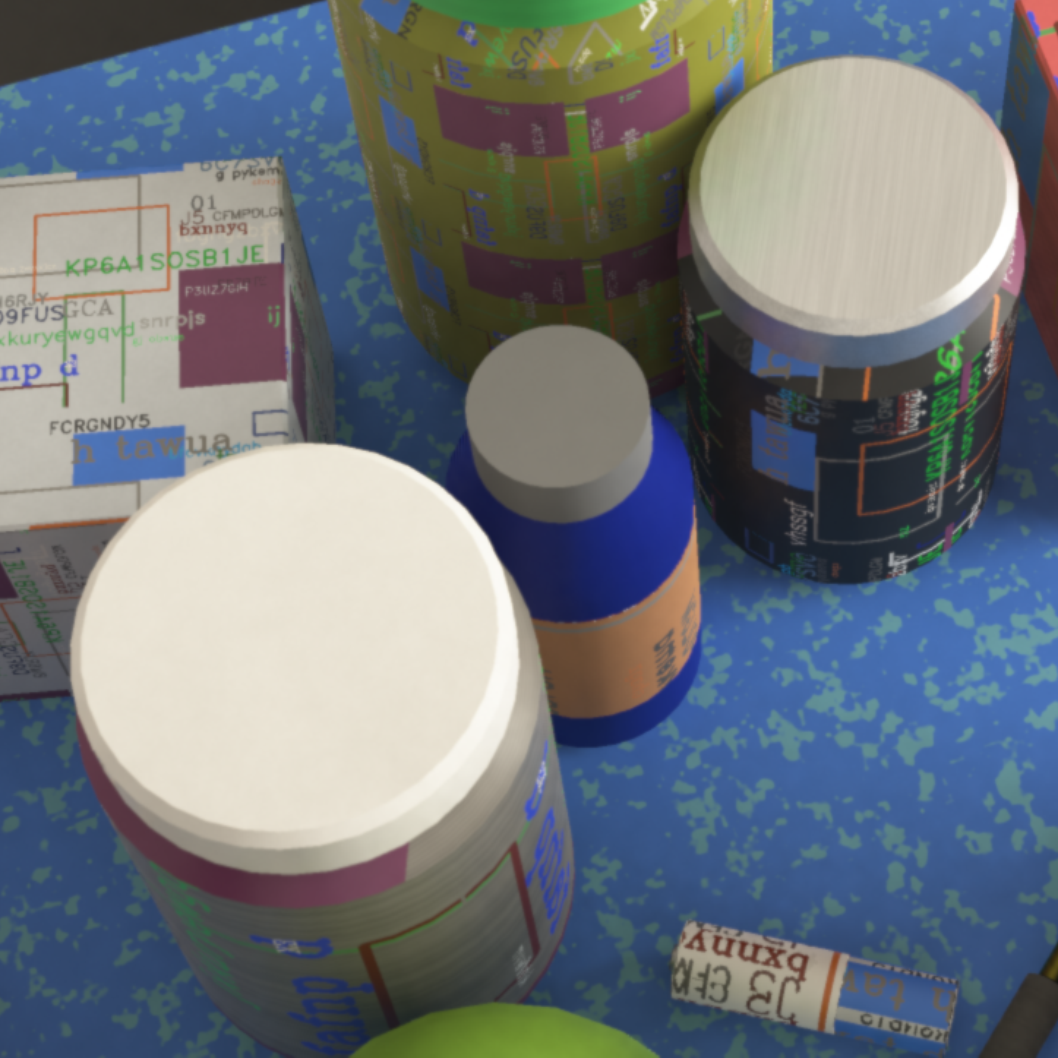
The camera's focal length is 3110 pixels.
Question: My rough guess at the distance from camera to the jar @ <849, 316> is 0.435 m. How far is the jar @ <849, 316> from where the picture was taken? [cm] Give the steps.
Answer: Actual span ≈ 5.8 cm
Opposite edges: (681, 319), (1016, 319)
Span in the image = 1016 − 681 = 335 px
Depth = focal length × actual span ÷ span in the image = 3110 × 5.8 ÷ 335 = 53.8 cm
